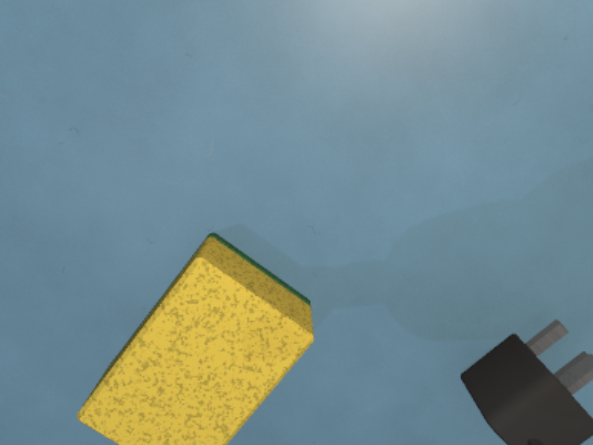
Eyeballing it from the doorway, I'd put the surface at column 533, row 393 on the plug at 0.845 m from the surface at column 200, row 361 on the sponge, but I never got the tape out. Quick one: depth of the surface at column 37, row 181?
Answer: 0.222 m.
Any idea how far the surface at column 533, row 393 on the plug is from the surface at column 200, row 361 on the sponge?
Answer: 0.136 m.
